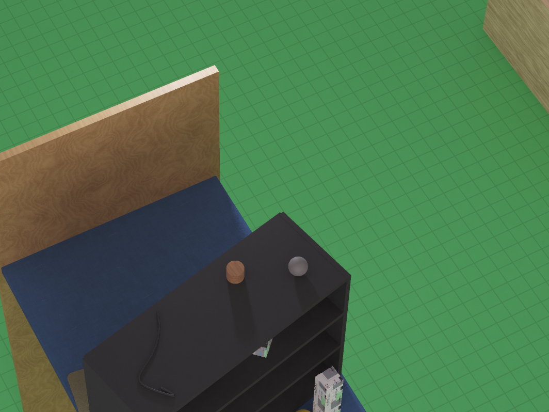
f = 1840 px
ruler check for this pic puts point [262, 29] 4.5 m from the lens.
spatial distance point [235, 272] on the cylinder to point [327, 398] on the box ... 0.3 m
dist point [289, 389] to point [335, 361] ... 0.09 m
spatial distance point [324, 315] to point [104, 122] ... 0.51 m
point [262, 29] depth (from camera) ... 4.5 m
